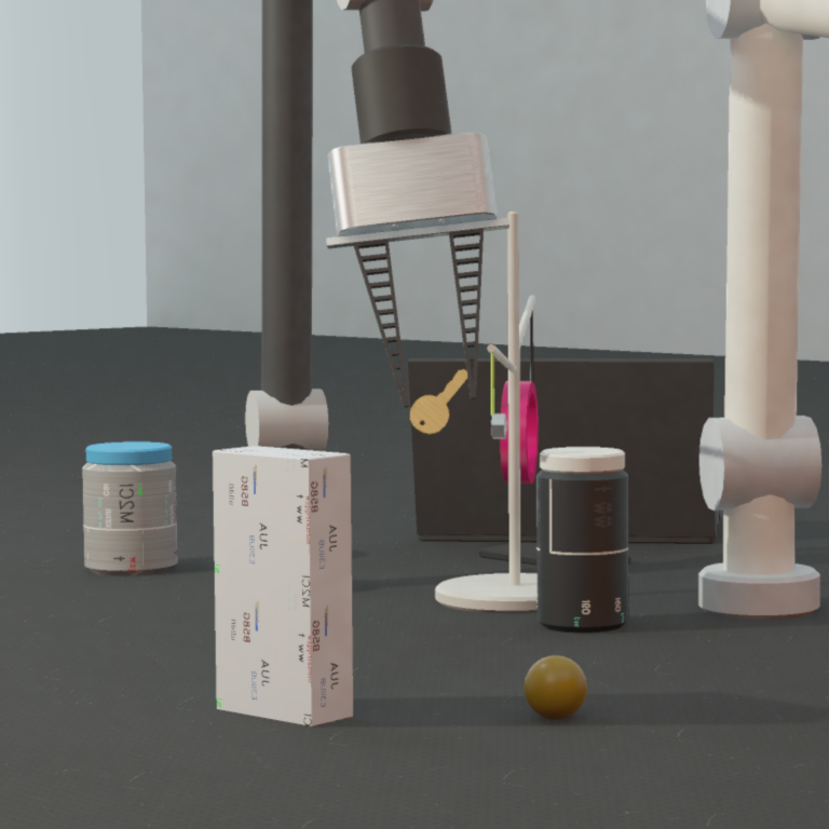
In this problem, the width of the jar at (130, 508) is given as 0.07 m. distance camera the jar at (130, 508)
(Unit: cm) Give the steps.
Physical size ≈ 7.0 cm (from the question)
Edge pixels: (83, 509), (176, 509)
Size in pixels = 176 - 83 = 93 px
Focal length ≈ 2380 px
Depth = focal length * physical size / size in pixels = 2380 * 7.0 / 93 = 179.1 cm
